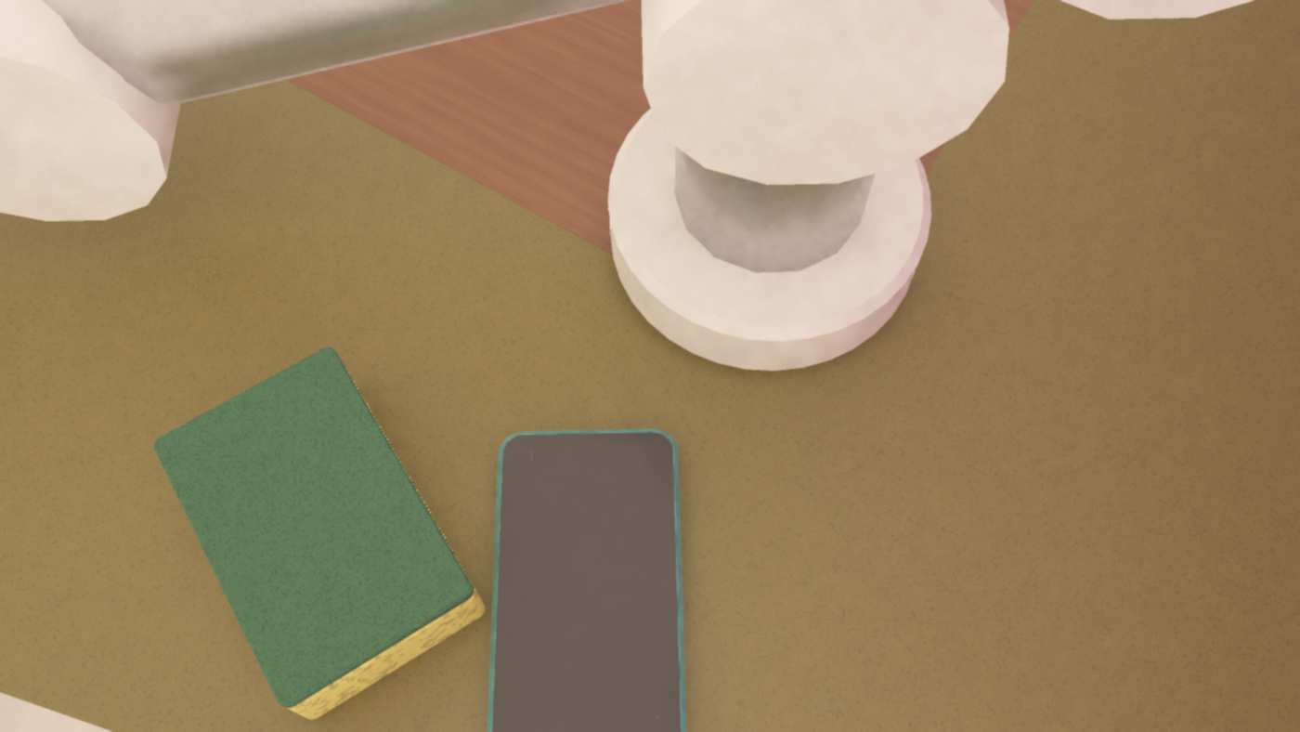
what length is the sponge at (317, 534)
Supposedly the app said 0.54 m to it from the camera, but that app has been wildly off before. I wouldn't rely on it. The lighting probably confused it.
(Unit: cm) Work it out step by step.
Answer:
Distance from the camera ≈ 41.3 cm
Edge pixels: (232, 398), (391, 671)
Span in pixels = √((391 - 232)² + (671 - 398)²) = 316 px
Focal length ≈ 1140 px
Actual span = distance from the camera · span in pixels / focal length = 41.3 · 316 / 1140 = 11.4 cm
